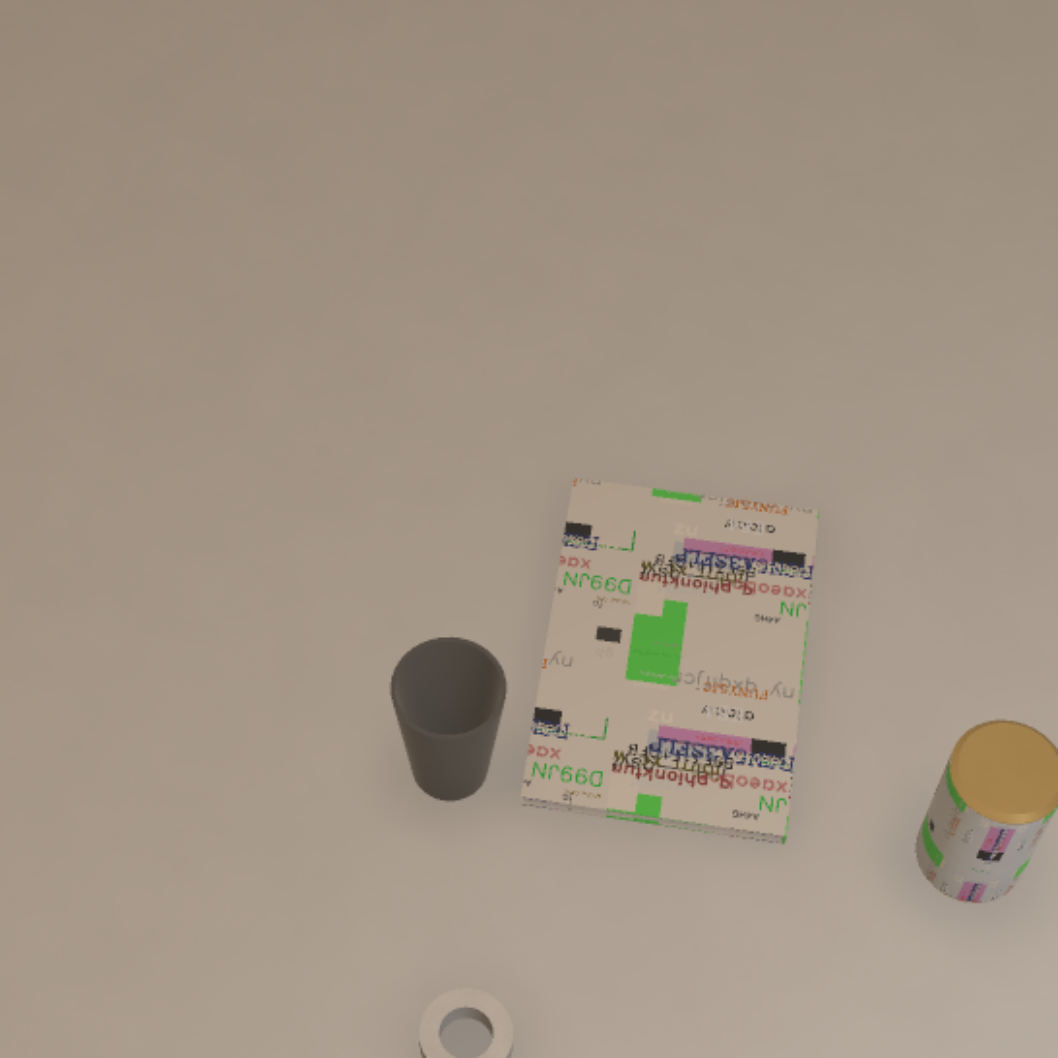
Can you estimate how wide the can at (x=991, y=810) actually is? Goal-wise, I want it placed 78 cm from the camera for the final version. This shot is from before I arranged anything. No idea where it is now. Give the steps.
Distance ≈ 126.7 cm
Opposite edges: (939, 785), (1041, 837)
Apparent size = sqrt((1041 - 939)^2 + (837 - 785)^2) = 114 px
Focal length ≈ 2210 px
True size = distance * apparent size / focal length = 126.7 * 114 / 2210 = 6.5 cm
